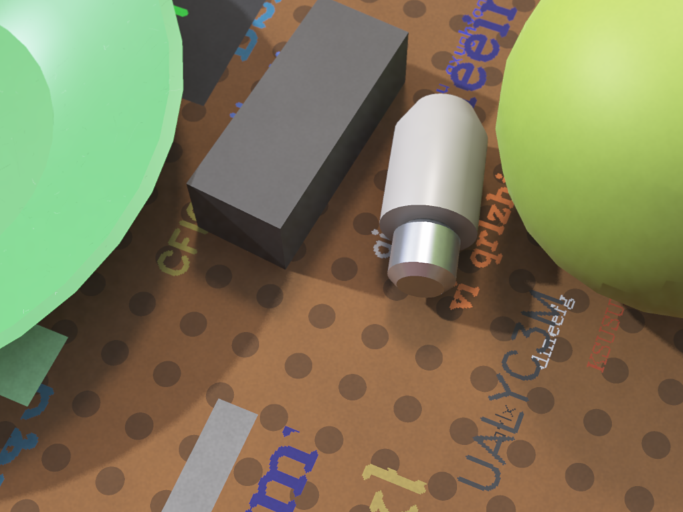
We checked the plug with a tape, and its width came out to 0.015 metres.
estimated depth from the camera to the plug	0.166 metres
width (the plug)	0.015 metres
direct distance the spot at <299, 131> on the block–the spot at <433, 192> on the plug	0.024 metres
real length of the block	0.045 metres
